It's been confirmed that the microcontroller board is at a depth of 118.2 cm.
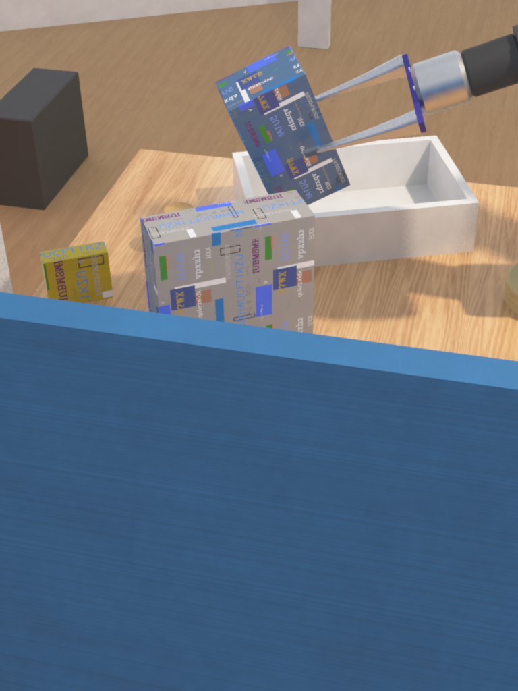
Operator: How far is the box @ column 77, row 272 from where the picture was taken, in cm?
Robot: 134.1 cm.
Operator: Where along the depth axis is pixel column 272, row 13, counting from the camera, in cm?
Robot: 445.2 cm.
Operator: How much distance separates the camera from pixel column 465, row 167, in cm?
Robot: 335.6 cm.
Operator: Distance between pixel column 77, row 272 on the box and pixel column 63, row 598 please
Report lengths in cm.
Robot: 76.3 cm.
